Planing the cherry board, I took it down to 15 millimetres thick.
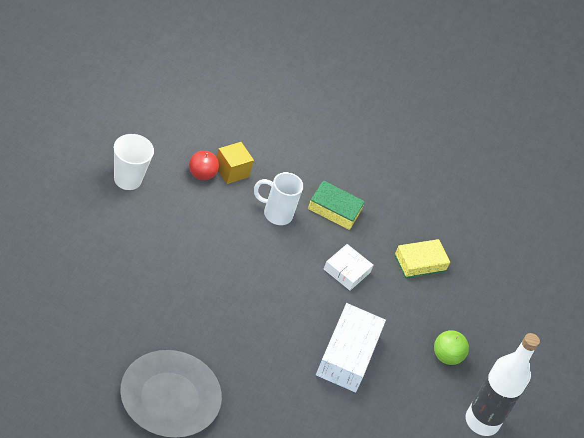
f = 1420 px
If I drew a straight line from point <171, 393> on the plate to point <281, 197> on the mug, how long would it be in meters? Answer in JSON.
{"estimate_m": 0.53}
